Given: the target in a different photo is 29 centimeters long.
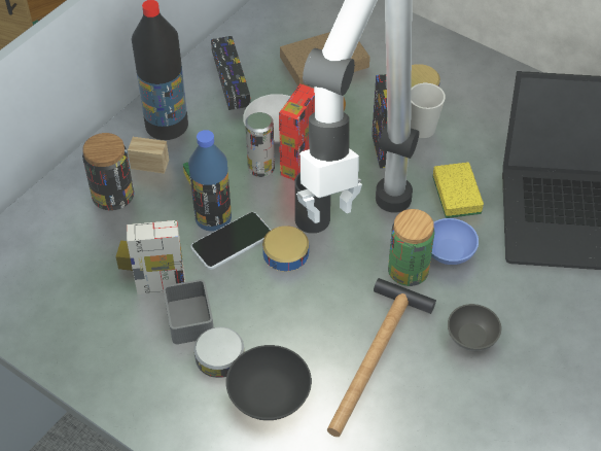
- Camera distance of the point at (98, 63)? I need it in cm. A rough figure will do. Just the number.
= 219
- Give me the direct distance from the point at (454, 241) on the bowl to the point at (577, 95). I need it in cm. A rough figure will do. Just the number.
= 36
